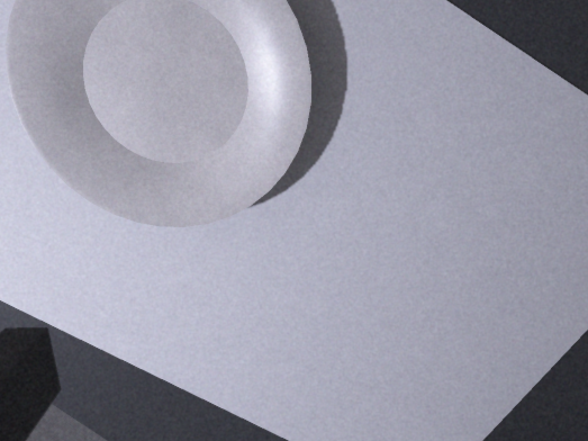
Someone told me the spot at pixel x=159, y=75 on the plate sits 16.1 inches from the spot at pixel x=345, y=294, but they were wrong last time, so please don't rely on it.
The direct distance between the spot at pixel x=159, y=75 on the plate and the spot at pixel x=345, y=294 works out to 6.9 inches.
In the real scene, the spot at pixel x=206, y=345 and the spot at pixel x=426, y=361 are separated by 5.9 inches, point to point.
